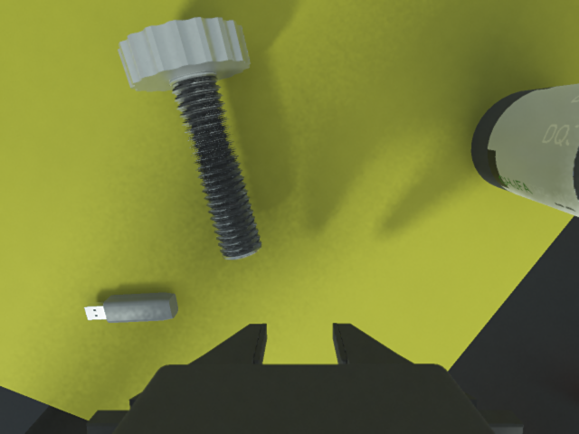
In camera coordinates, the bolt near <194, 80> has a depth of 5 inches.
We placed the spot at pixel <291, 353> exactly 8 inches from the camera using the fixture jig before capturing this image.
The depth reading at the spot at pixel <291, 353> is 8 inches.
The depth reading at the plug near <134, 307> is 7 inches.
